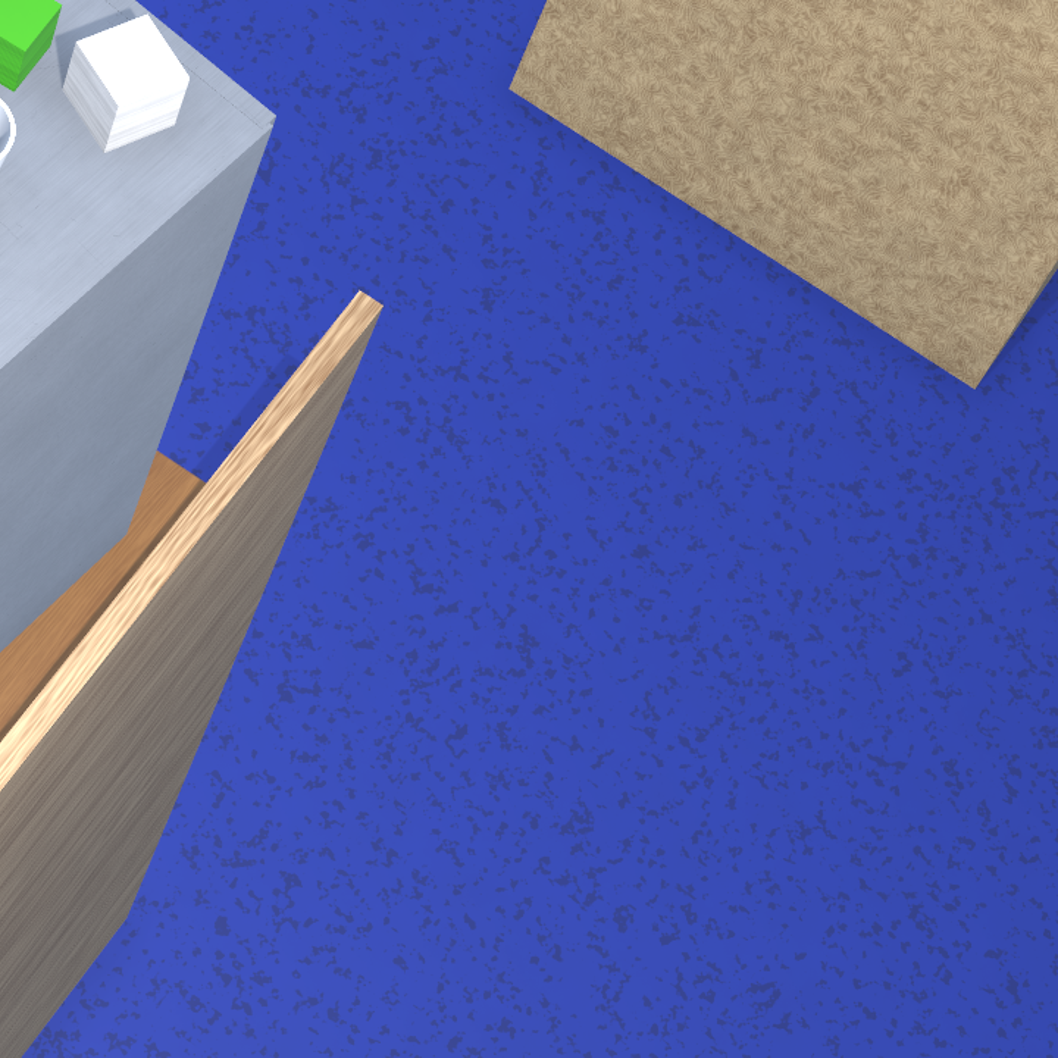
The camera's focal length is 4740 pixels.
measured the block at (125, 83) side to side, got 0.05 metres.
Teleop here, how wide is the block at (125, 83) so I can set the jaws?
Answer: 0.05 metres
